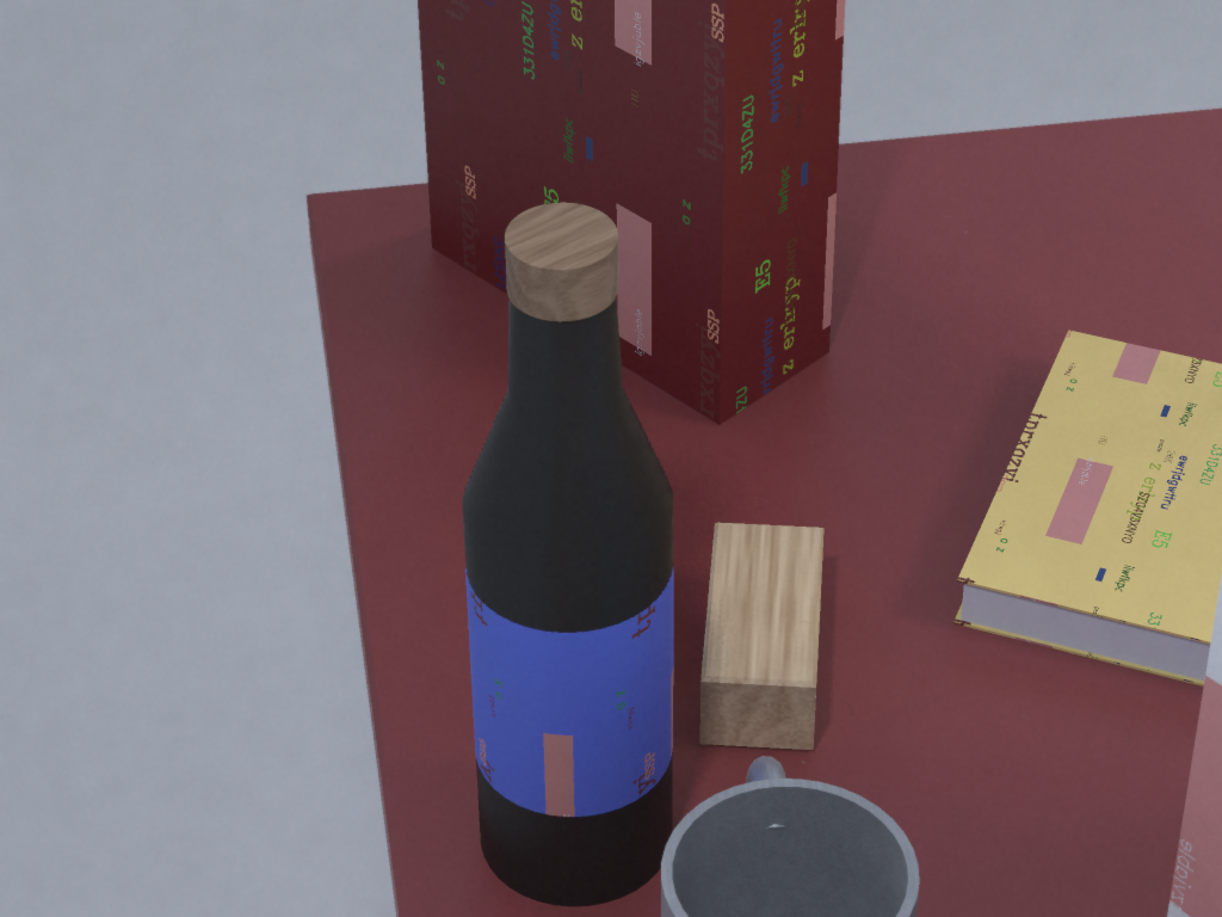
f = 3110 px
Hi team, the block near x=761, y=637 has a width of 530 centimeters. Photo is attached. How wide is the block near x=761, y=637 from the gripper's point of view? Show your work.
530 centimeters can't be right, so I'll go by the picture.
Distance ≈ 99.5 cm
Opposite edges: (705, 633), (817, 638)
Span in pixels = √((817 − 705)² + (638 − 633)²) = 112 px
Real span = distance × span in pixels ÷ focal length = 99.5 × 112 ÷ 3110 = 3.6 cm
